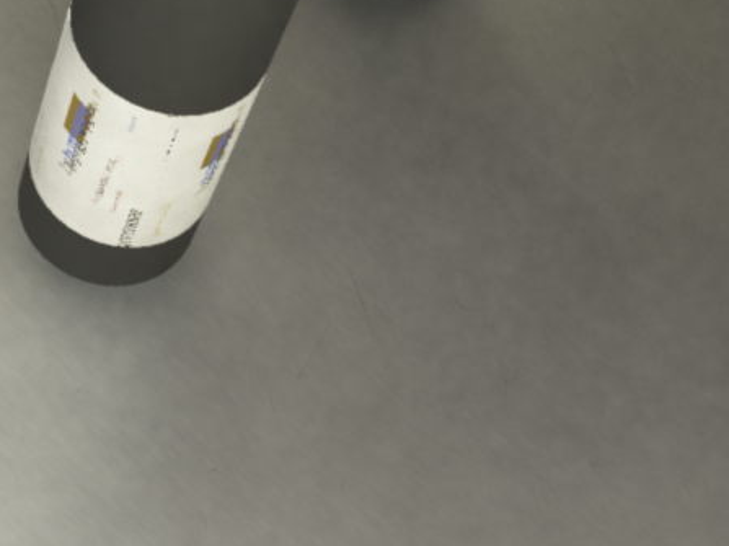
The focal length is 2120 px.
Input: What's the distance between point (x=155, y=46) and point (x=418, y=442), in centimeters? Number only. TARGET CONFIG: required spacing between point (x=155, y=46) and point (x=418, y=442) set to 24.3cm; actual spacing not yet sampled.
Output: 26.9
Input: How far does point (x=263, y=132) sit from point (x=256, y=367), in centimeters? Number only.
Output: 13.1
